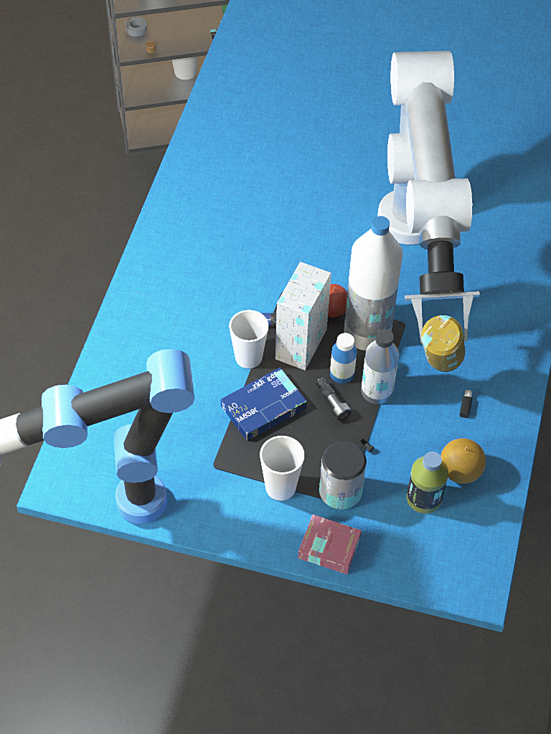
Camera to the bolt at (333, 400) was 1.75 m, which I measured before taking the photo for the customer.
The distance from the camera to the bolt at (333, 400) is 1.75 m.
